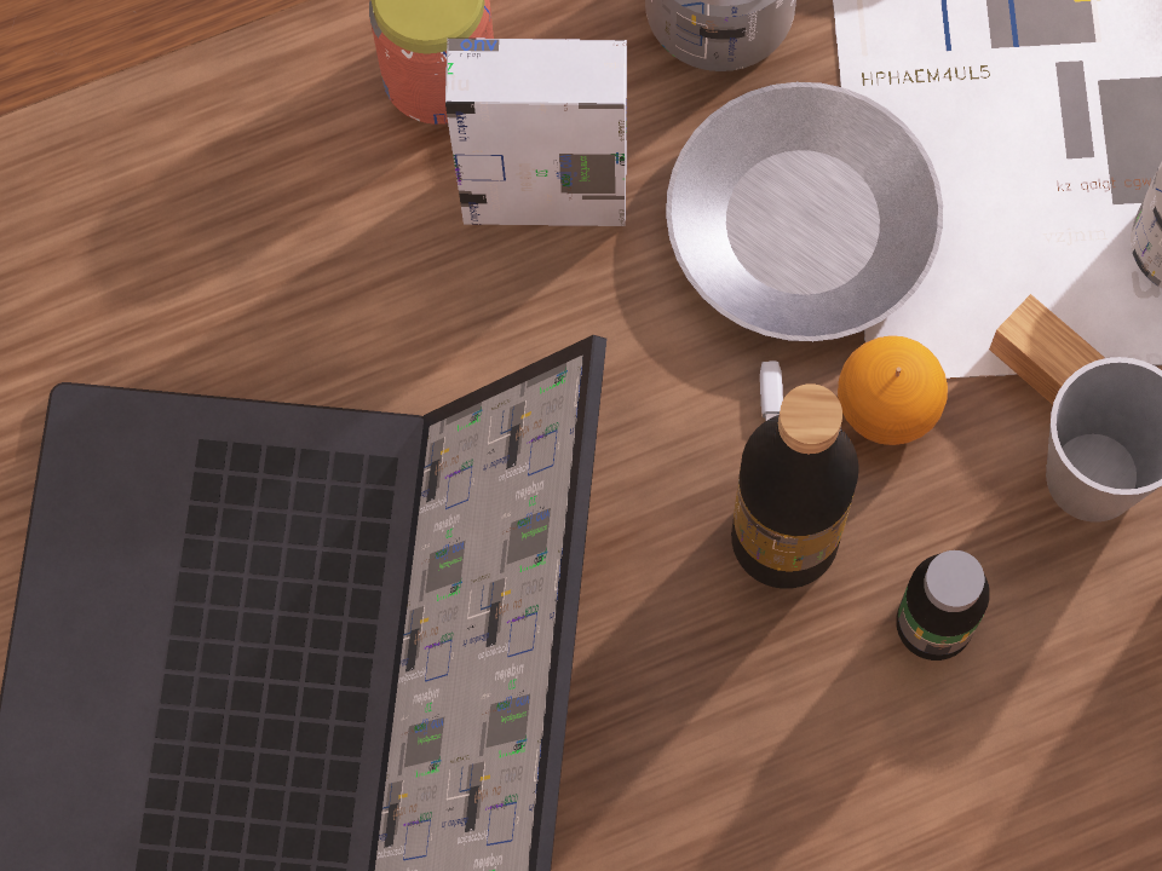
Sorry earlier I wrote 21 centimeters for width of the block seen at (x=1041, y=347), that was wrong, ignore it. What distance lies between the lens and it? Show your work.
Actual span ~ 4.7 cm
Endpoints: (1007, 319), (1071, 374)
Apparent span = sqrt((1071 - 1007)**2 + (374 - 319)**2) = 84 px
Focal length ~ 2860 px
Distance = focal length * actual span / apparent span = 2860 * 4.7 / 84 = 160.0 cm
